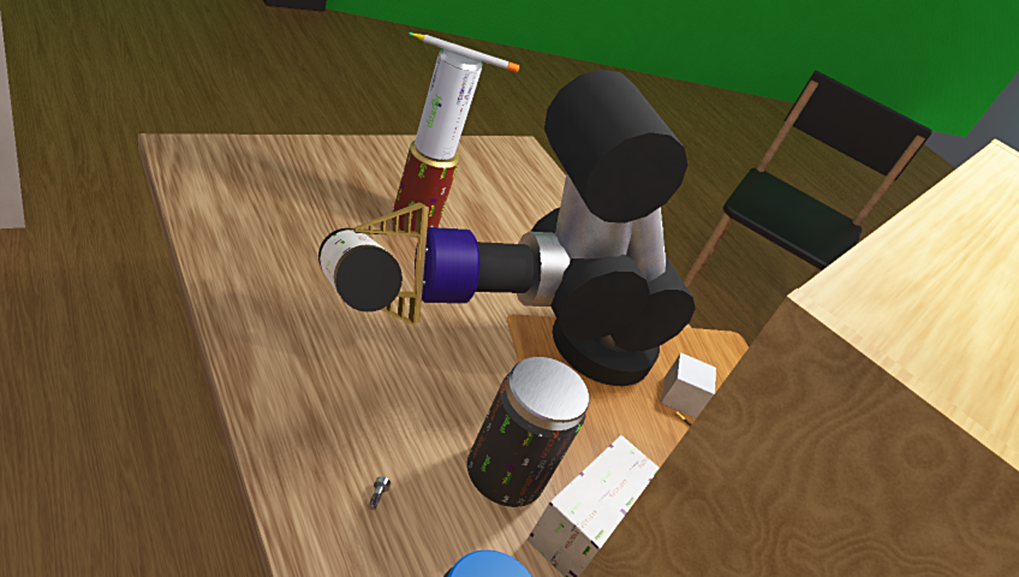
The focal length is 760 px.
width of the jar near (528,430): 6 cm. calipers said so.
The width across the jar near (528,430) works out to 6 cm.
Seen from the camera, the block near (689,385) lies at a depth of 67.3 cm.
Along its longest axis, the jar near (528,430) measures 11.2 cm.
